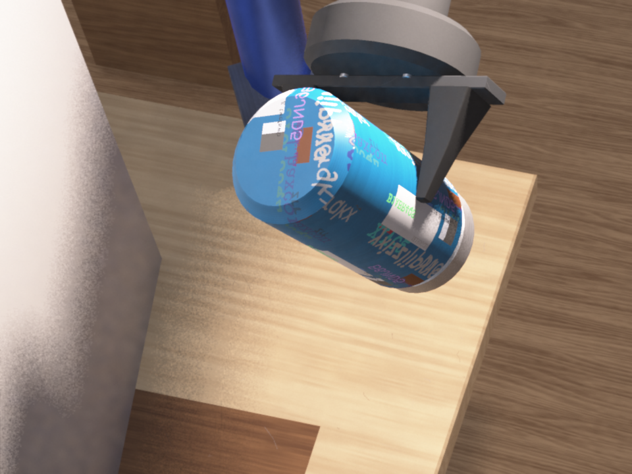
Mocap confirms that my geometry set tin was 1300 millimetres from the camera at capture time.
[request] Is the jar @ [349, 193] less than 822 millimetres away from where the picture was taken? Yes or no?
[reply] yes
